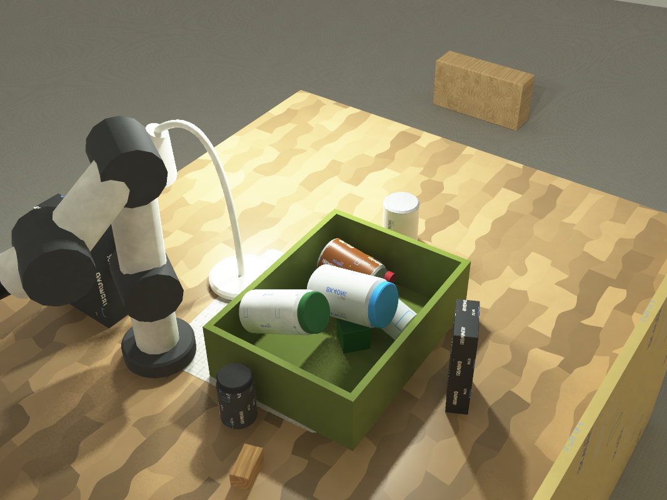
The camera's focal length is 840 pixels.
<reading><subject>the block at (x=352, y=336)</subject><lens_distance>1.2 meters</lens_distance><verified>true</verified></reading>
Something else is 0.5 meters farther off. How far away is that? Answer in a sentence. It works out to 1.7 meters.
